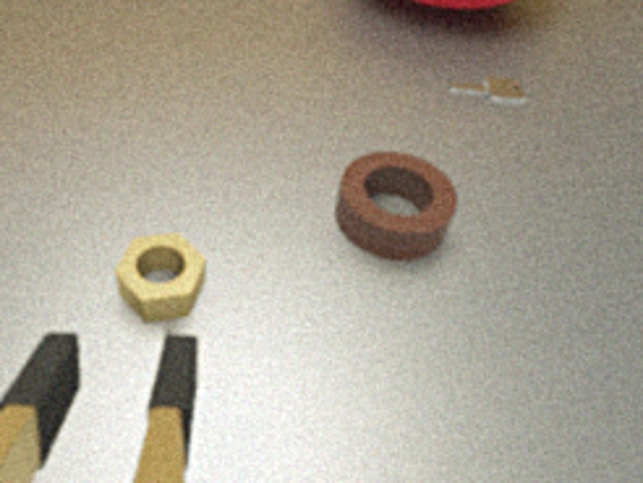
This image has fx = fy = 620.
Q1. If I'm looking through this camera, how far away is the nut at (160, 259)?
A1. 0.256 m

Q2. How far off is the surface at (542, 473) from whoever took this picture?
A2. 0.231 m

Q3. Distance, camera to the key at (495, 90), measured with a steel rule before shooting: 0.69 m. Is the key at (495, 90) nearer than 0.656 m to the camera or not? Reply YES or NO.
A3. NO

